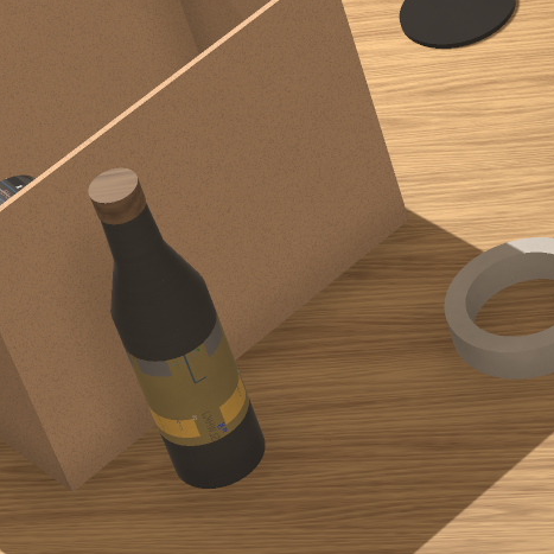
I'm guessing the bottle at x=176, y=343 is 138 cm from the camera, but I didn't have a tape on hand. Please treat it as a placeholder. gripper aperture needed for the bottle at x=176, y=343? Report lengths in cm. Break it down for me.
Distance from the camera ≈ 178.0 cm
Opposite edges: (123, 346), (214, 309)
Size in the image = √((214 - 123)² + (346 - 309)²) = 98 px
Focal length ≈ 2960 px
Physical size = distance from the camera · size in the image / focal length = 178.0 · 98 / 2960 = 5.9 cm
